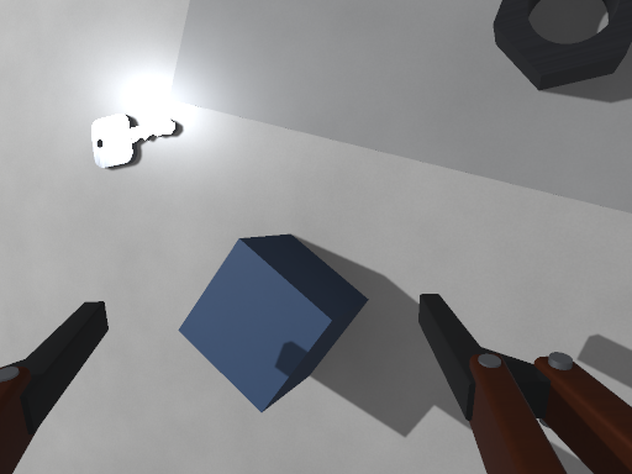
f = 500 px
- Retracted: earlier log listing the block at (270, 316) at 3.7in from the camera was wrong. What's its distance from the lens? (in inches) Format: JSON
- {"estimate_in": 6.5}
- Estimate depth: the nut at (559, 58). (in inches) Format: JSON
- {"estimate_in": 5.9}
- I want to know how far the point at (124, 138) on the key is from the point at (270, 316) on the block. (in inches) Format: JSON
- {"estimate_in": 4.9}
